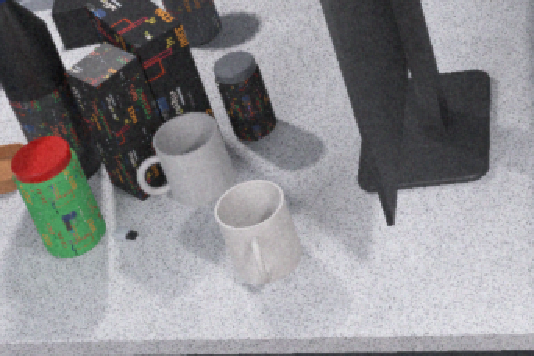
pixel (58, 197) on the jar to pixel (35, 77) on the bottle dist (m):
0.18
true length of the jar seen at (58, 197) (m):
0.16
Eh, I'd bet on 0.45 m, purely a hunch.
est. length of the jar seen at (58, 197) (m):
0.16
